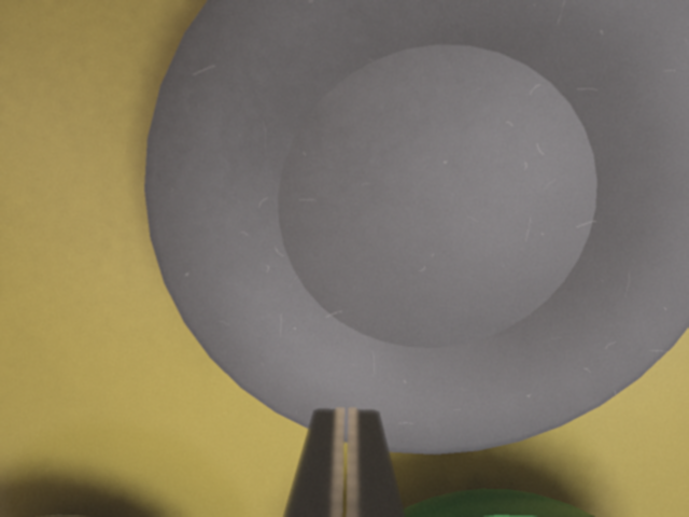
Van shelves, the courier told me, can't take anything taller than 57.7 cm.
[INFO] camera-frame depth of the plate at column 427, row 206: 18.8 cm.
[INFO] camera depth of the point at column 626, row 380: 20 cm.
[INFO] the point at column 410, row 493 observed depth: 25 cm.
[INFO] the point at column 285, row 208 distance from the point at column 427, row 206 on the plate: 5.2 cm.
